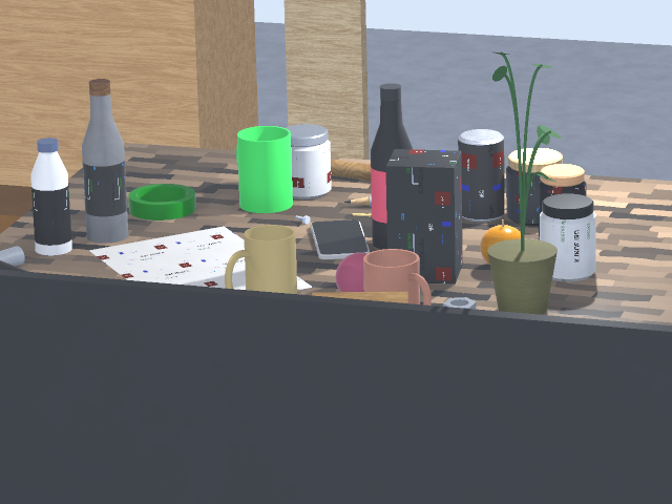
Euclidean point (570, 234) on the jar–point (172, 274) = 1.8 feet
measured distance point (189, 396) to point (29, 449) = 0.8 feet
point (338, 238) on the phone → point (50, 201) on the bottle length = 1.3 feet
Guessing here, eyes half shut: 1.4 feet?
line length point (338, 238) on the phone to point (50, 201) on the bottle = 1.3 feet
